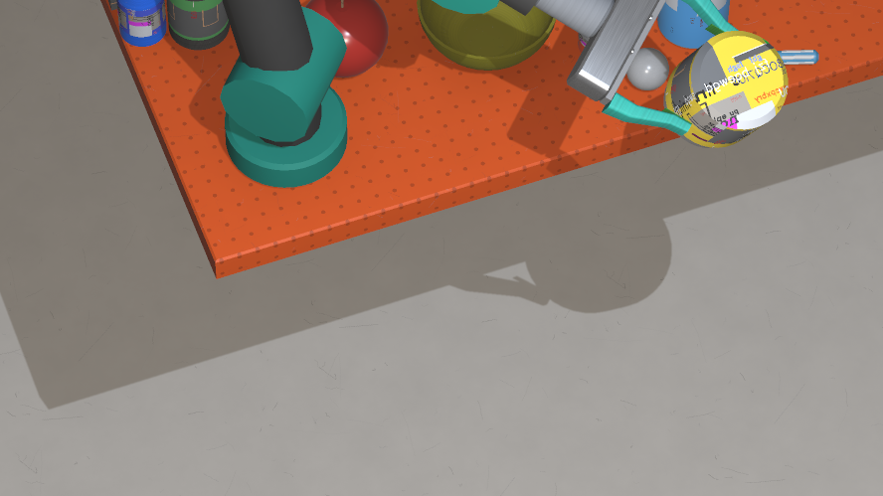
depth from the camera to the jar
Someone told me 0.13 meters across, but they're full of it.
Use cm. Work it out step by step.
True size ≈ 9.6 cm
Edges: (684, 118), (778, 53)
Size in pixels = √((778 - 684)² + (118 - 53)²) = 114 px
Focal length ≈ 4180 px
Depth = focal length × true size / size in pixels = 4180 × 9.6 / 114 = 352.0 cm
